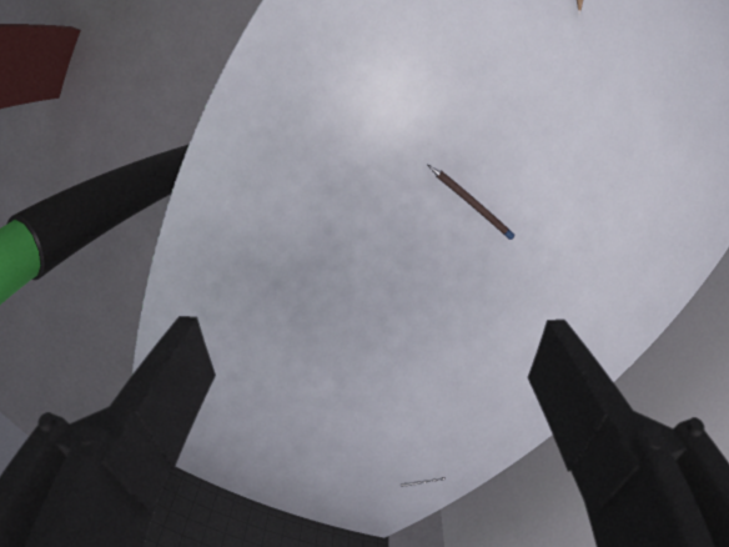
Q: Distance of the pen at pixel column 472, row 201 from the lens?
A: 266 mm.
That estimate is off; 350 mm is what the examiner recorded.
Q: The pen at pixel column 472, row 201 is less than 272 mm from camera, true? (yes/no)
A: No.
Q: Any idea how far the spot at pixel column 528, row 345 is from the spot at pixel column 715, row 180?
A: 388 mm.
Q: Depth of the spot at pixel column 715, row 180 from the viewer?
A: 309 mm.
